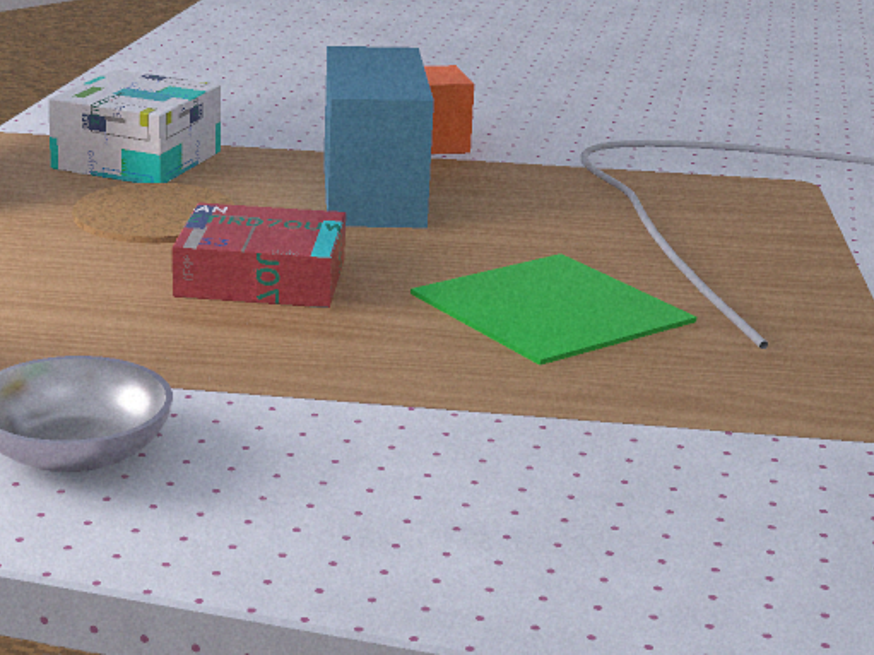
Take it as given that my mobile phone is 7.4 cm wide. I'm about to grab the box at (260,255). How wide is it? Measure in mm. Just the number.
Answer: 87
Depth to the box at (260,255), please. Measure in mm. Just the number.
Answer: 867
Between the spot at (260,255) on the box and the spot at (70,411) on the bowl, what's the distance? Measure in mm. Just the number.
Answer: 162
